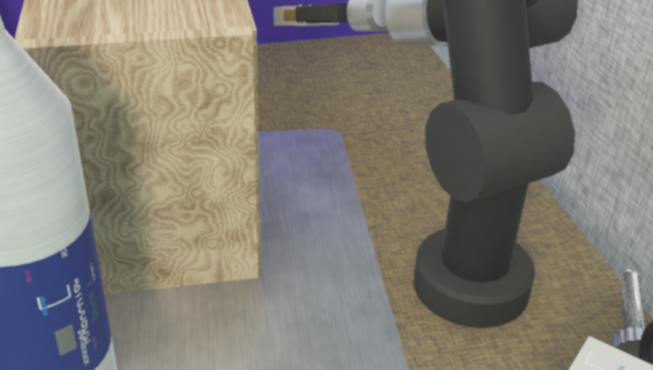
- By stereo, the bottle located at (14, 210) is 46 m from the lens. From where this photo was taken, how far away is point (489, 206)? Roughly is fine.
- About 62 cm from the camera.
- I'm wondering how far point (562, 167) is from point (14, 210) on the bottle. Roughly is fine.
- About 39 cm apart.
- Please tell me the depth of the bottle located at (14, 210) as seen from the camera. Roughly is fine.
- It looks closer to 46 cm, so I'd double-check that 46 m.
